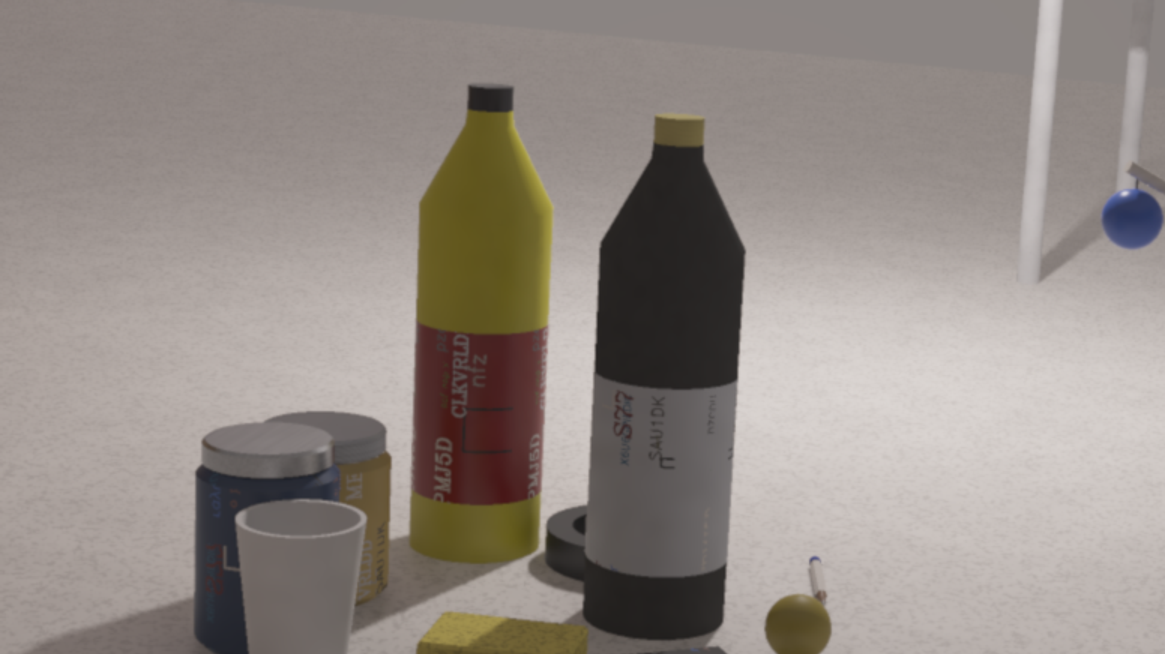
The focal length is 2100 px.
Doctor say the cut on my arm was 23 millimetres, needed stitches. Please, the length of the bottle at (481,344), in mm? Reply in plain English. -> Estimated 314 millimetres.
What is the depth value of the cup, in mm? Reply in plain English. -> 1111 millimetres, roughly.
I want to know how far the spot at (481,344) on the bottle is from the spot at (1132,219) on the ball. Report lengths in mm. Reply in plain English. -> Around 456 millimetres, point to point.
